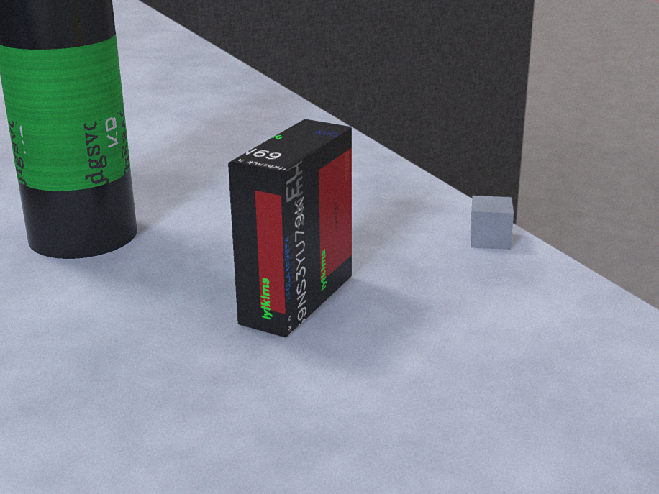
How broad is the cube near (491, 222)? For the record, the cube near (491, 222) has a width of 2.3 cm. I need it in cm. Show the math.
Real span = 2.3 cm (given)
Answer: 2.3 cm
